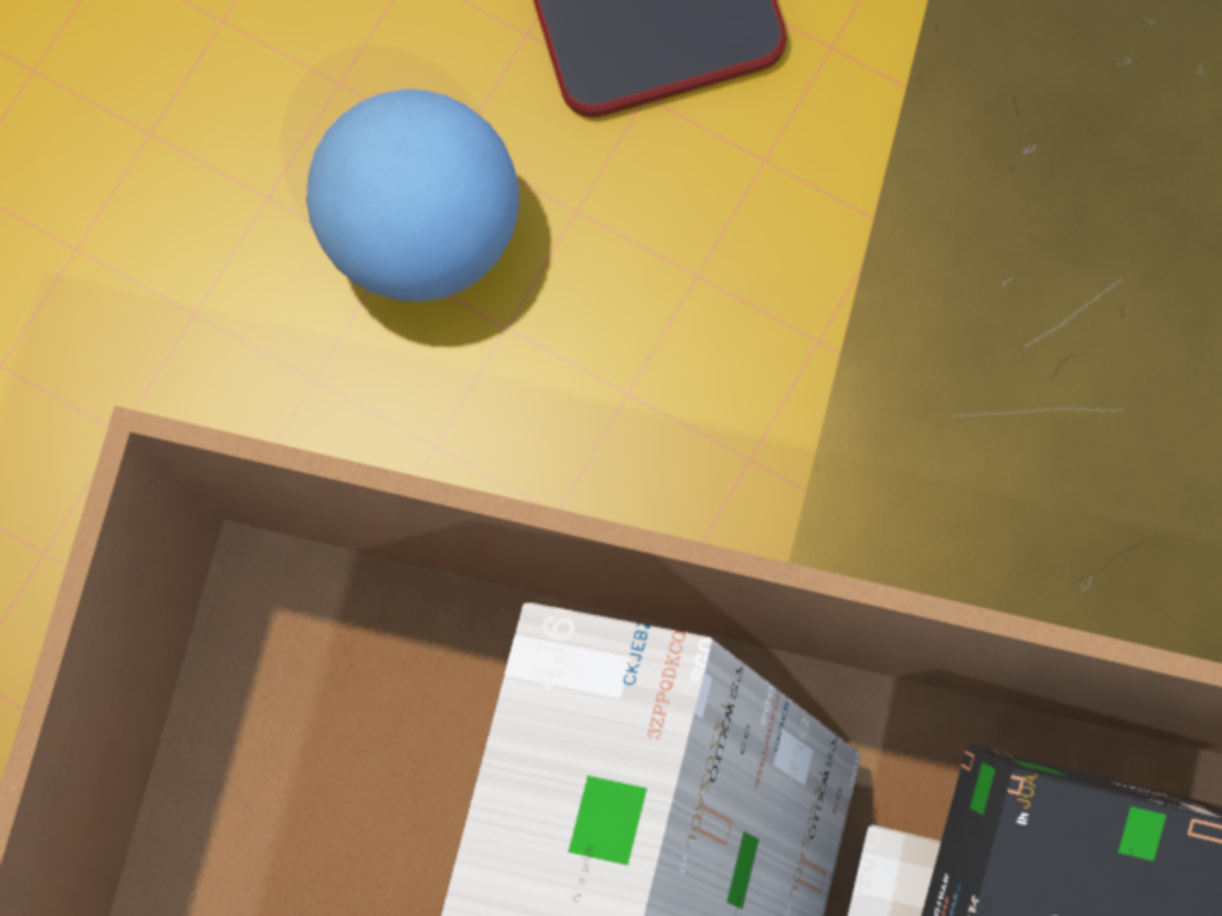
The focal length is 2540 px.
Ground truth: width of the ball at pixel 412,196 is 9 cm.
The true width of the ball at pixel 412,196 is 9 cm.
